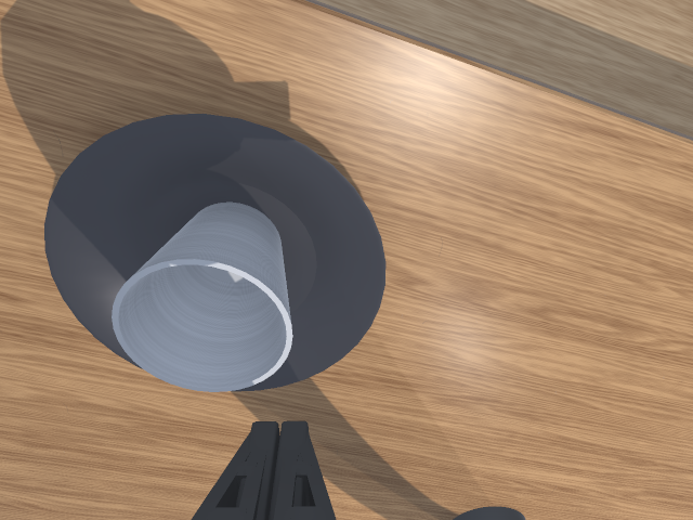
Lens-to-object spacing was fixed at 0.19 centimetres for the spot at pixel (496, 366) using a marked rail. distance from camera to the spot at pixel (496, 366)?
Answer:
It looks closer to 36.4 centimetres, so I'd double-check that 0.19 centimetres.
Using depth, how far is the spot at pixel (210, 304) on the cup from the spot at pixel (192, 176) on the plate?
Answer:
around 8 centimetres
